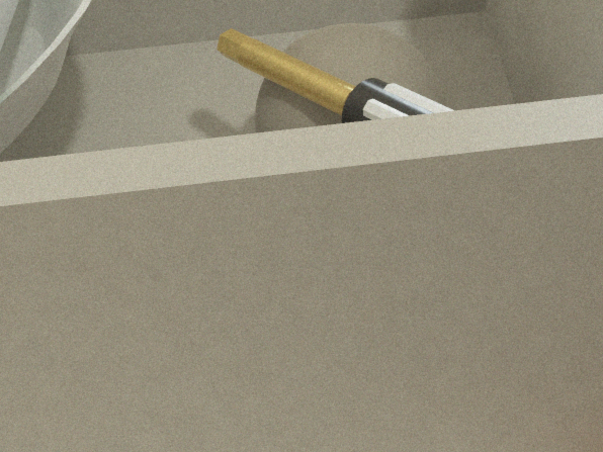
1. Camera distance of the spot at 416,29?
15.8 inches
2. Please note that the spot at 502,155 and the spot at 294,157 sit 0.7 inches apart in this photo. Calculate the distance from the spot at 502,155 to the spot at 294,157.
0.7 inches
